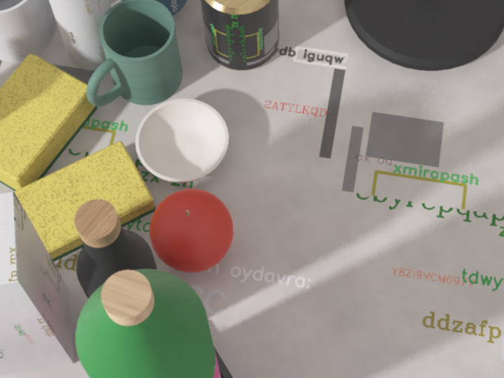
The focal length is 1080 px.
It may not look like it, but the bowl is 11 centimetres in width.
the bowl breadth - 11 centimetres
